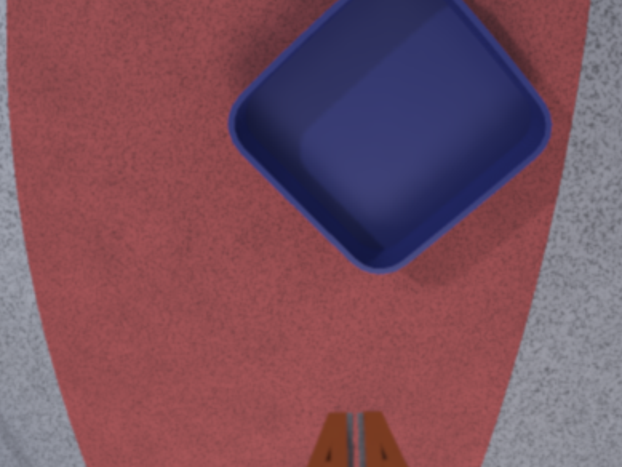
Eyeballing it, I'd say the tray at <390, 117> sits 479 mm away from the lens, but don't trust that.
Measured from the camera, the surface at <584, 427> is 1417 mm away.
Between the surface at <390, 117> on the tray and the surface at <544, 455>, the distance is 1549 mm.
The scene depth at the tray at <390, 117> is 382 mm.
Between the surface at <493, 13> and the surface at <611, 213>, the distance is 1011 mm.
